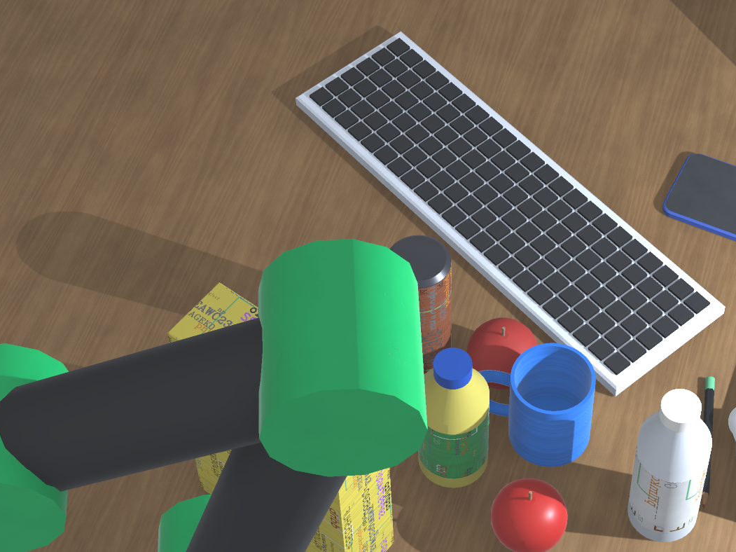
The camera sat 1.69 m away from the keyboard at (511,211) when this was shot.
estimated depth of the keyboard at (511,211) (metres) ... 1.69
